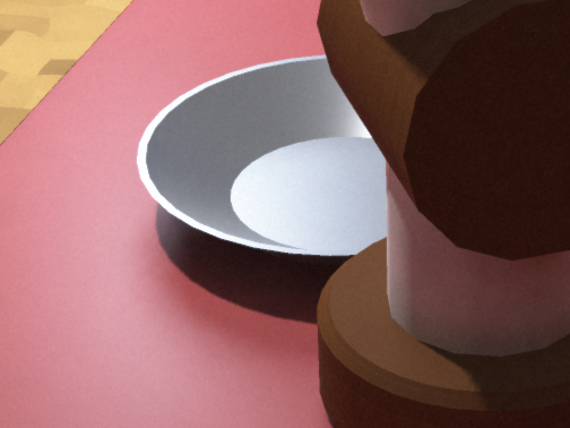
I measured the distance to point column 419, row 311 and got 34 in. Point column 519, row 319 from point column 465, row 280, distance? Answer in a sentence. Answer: It comes to 1.2 in.
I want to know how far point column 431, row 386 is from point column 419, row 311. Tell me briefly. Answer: 1.4 in
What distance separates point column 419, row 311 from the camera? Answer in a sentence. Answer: The depth is 34 in.
